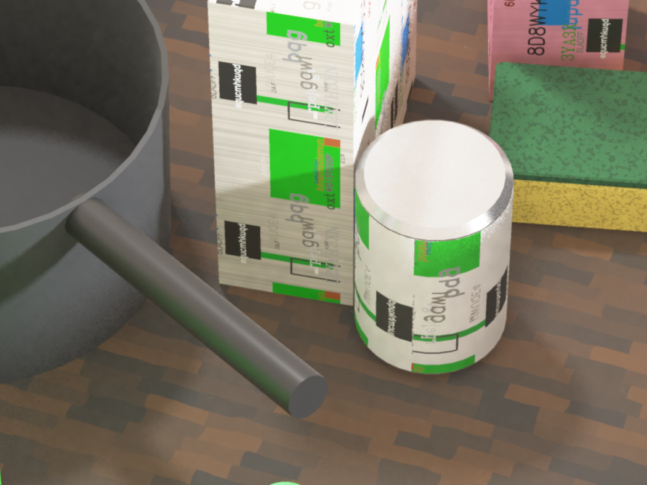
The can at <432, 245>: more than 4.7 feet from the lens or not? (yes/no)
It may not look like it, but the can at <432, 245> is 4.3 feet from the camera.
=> no
